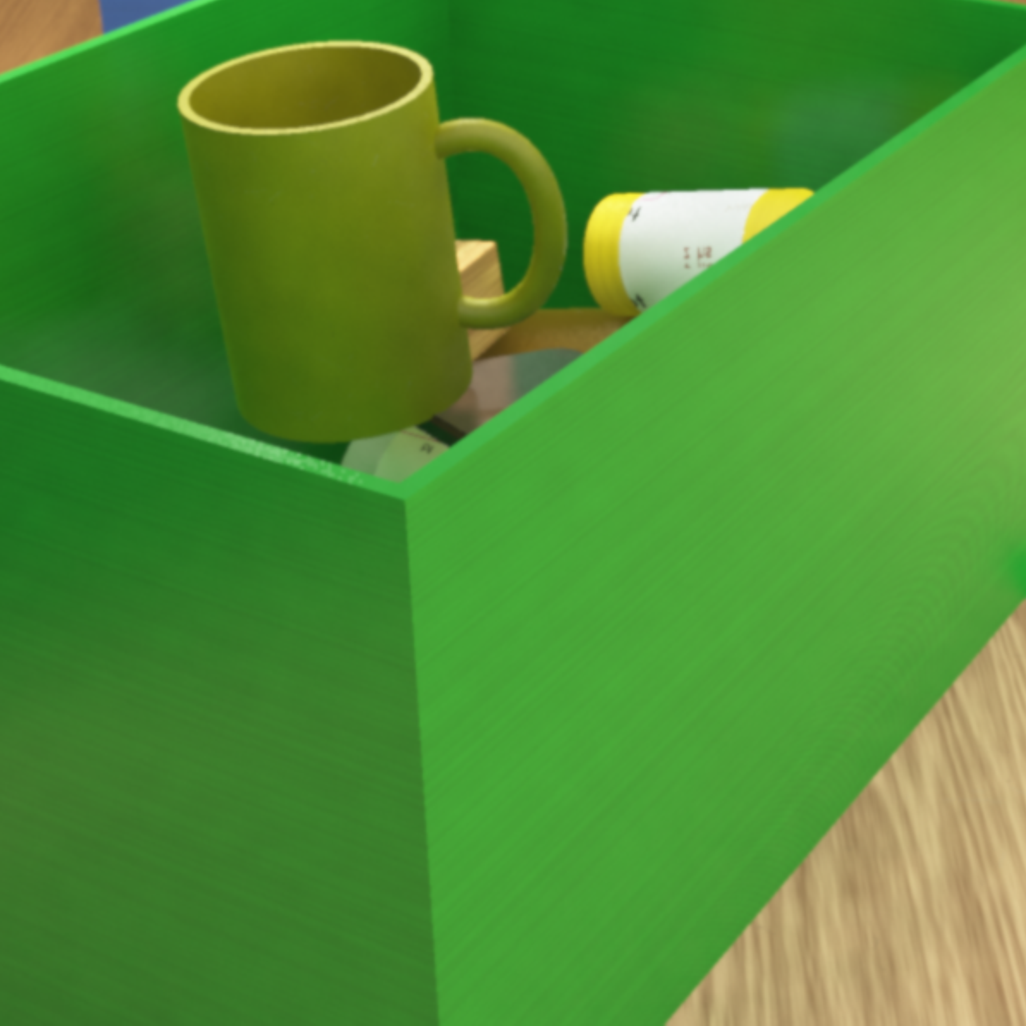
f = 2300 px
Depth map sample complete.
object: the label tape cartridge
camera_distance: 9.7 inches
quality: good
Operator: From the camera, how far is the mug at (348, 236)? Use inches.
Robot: roughly 27.1 inches
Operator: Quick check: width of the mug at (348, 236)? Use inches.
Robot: roughly 4.3 inches
